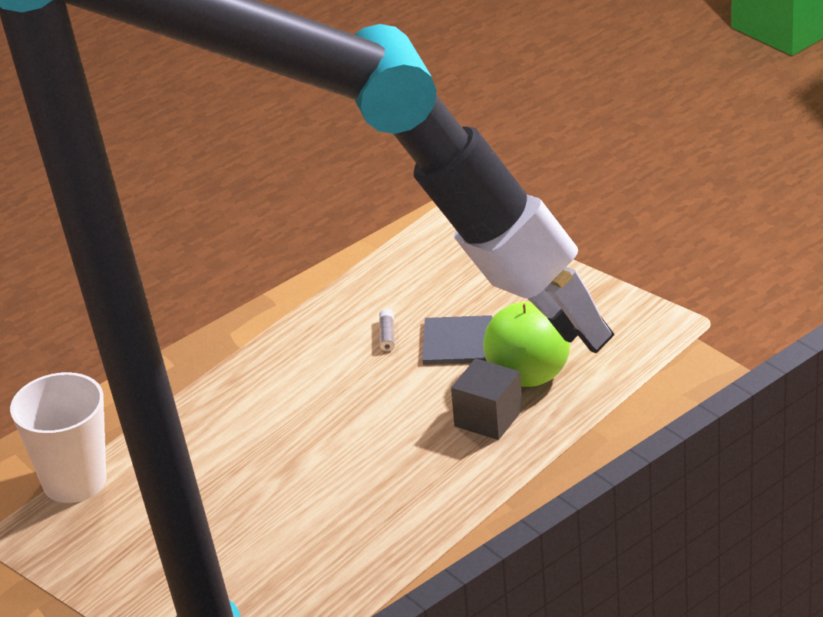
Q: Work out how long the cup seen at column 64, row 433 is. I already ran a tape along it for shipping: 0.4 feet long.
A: 0.4 feet.
